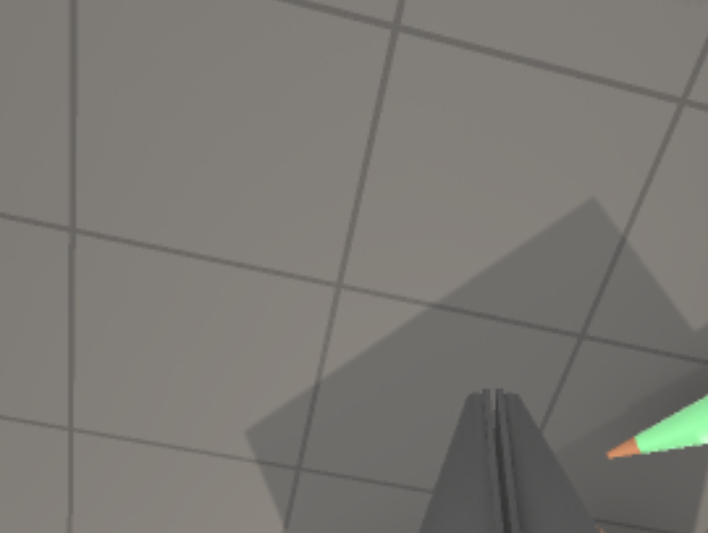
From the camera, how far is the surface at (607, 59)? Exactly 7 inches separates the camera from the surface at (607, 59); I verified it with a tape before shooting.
7 inches.
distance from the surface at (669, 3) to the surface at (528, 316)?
About 3.4 inches.
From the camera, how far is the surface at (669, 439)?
About 8.5 inches.
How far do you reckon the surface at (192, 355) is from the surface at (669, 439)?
About 5.5 inches.
